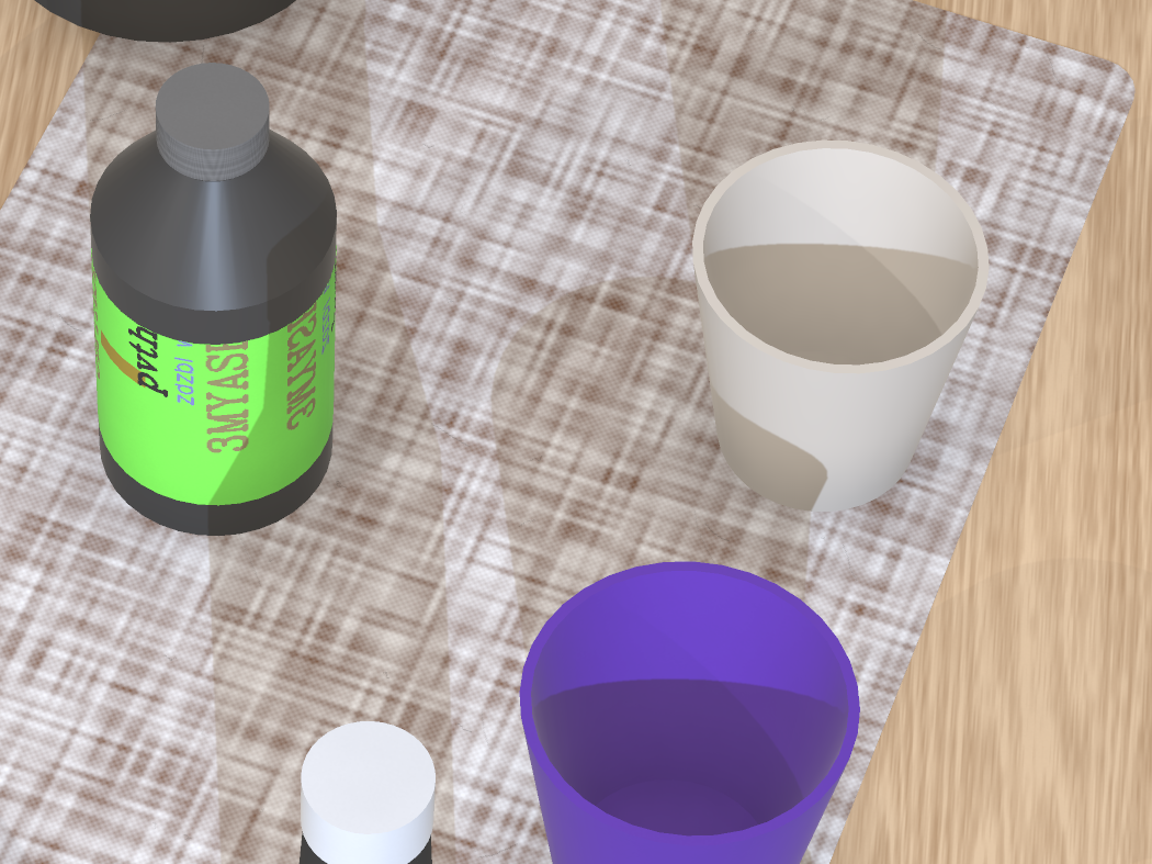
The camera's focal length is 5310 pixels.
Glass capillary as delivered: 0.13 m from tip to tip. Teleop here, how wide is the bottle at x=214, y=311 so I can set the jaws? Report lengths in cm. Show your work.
Distance: about 144.8 cm
Opposite edges: (93, 299), (335, 299)
Apparent size = 335 - 93 = 242 px
Actual size = distance * apparent size / focal length = 144.8 * 242 / 5310 = 6.6 cm
